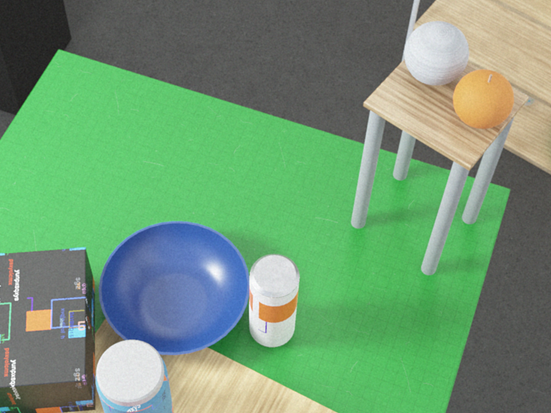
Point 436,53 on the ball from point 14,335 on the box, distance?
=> 53.5 cm
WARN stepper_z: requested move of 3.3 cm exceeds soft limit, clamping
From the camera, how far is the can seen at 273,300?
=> 106.8 cm
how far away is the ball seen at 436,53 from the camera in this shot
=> 102.2 cm
